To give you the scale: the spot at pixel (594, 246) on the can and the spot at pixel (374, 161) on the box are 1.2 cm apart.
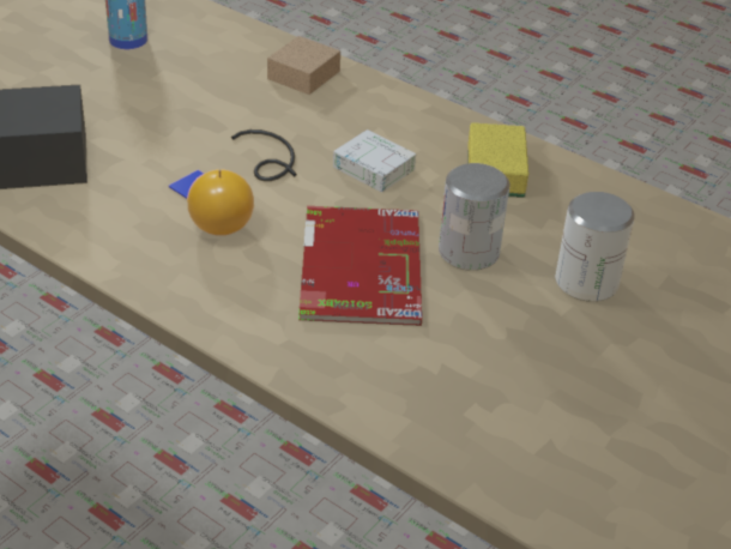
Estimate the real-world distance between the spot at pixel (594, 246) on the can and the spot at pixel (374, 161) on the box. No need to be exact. Roughly 34 cm. The 1.2 cm figure must have the wrong number or unit.
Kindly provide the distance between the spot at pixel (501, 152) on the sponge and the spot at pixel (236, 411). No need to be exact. 91 cm
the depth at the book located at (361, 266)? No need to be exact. 150 cm
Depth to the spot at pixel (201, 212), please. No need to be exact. 150 cm
